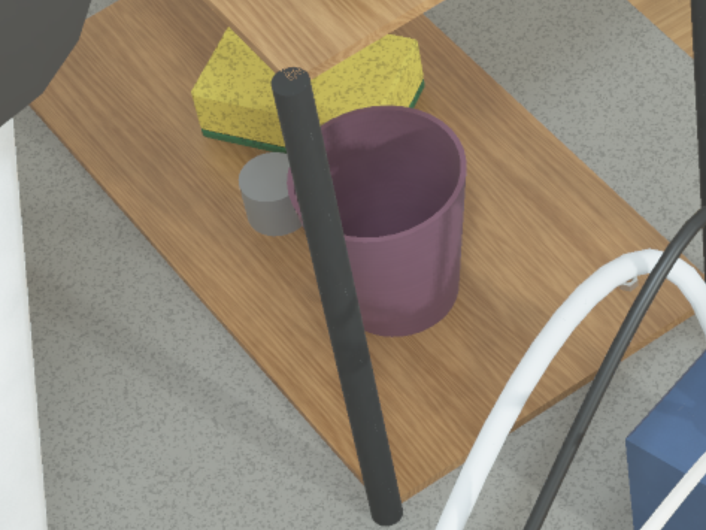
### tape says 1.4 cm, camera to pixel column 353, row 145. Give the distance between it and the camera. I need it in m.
About 1.38 metres, going by the photo. Is 1.4 cm a typo?

